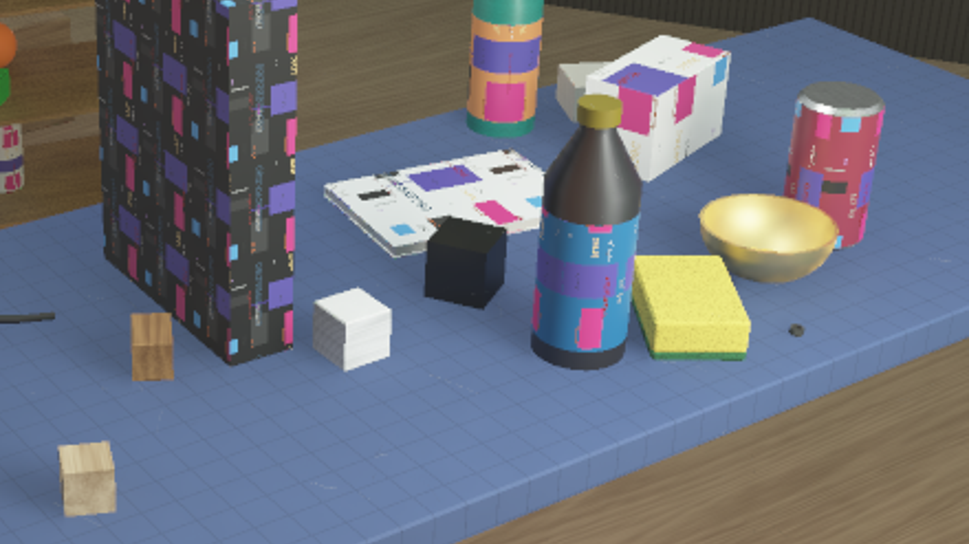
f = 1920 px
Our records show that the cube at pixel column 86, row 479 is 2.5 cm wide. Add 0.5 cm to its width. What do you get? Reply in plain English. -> It works out to 3 cm.
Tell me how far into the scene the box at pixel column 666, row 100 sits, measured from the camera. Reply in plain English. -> The camera sees the box at pixel column 666, row 100 at a depth of 124.3 cm.
